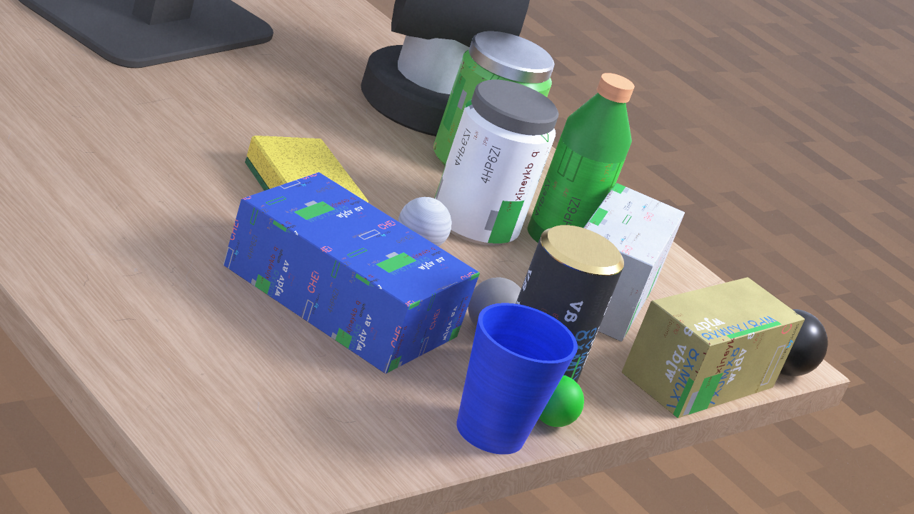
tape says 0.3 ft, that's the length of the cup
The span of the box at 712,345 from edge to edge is 0.3 ft.
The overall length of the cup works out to 0.3 ft.
